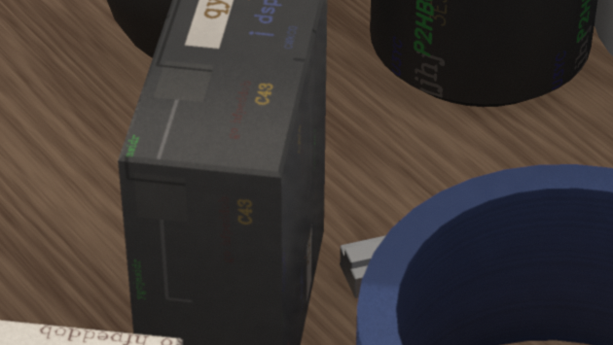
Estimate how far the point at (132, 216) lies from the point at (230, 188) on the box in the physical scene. Around 2.2 centimetres.
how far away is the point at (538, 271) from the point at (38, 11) Around 17.9 centimetres.
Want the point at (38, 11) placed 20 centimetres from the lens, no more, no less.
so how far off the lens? Around 51.4 centimetres.
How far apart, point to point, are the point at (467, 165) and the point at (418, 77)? Around 2.8 centimetres.
